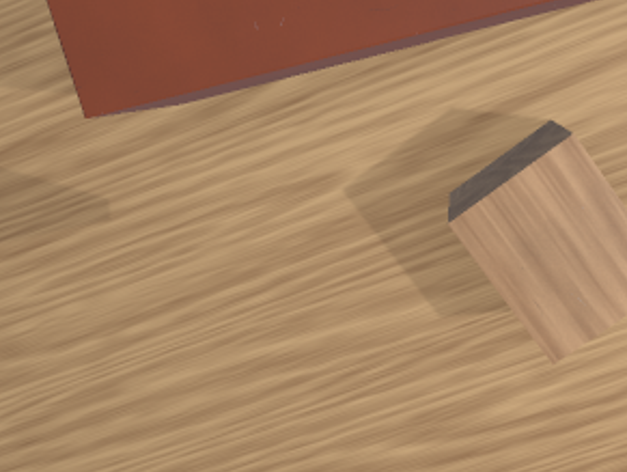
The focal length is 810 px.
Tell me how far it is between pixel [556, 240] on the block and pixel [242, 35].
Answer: Roughly 130 millimetres
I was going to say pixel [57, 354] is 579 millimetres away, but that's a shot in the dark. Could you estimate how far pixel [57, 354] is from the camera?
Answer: Roughly 412 millimetres
